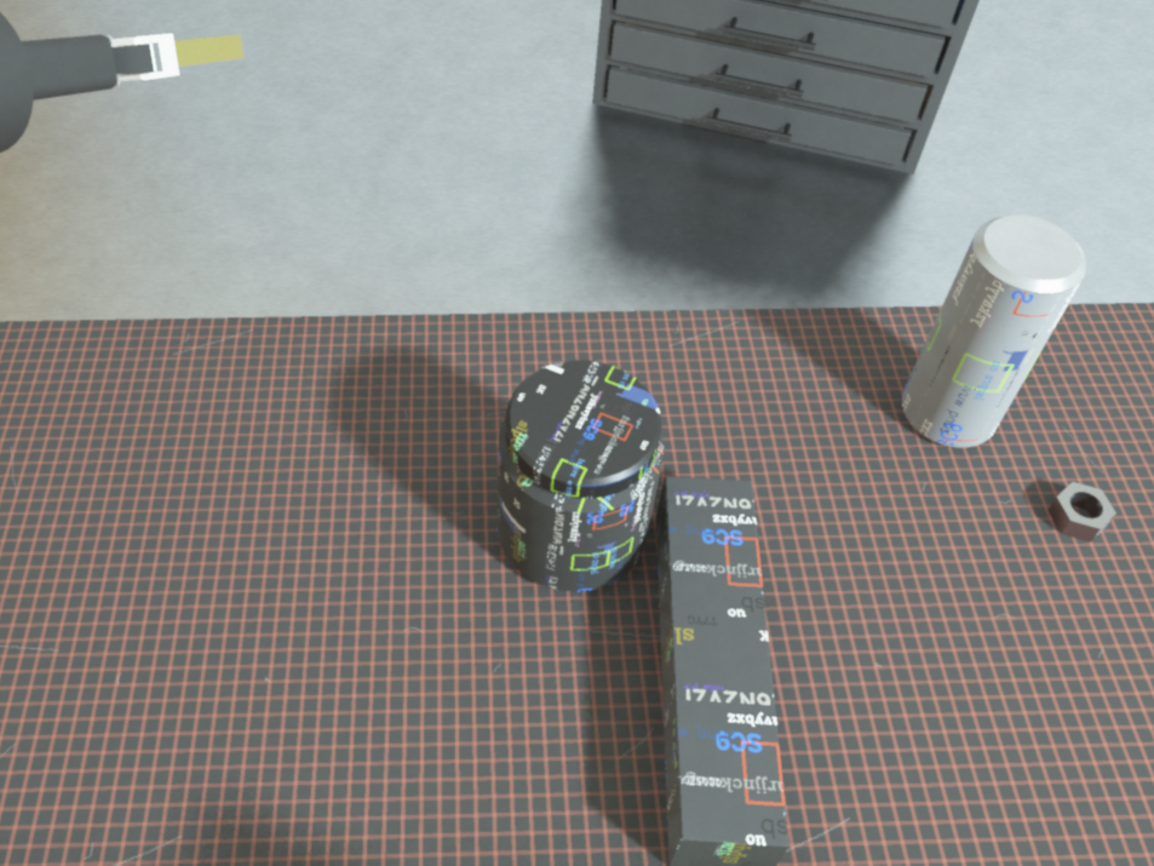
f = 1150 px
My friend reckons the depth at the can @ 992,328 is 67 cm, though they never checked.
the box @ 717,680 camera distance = 51.4 cm
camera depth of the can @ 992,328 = 57 cm
